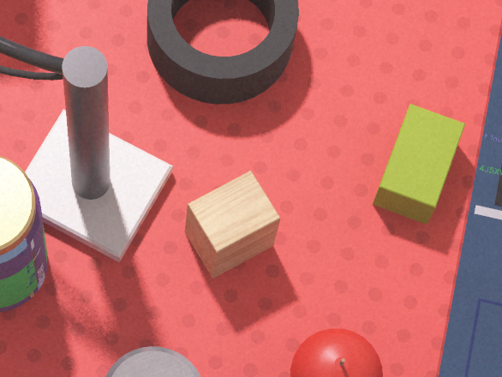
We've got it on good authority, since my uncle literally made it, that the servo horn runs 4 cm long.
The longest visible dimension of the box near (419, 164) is 8 cm.
